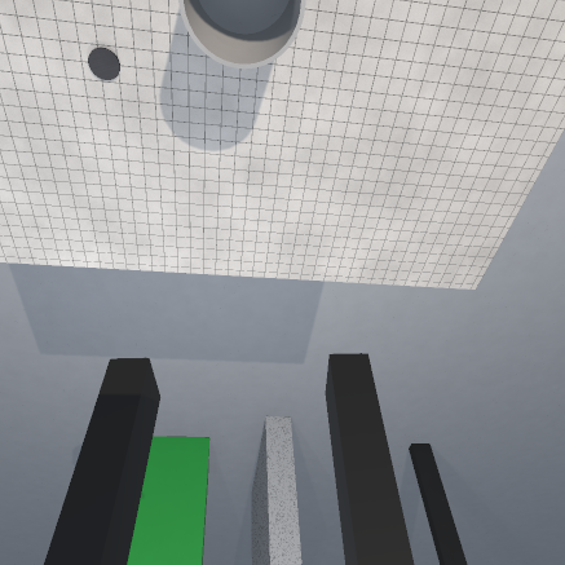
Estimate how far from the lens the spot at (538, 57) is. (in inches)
15.5 inches.
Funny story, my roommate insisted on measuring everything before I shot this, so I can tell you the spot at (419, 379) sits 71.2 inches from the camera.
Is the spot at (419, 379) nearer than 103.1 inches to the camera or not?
Yes.
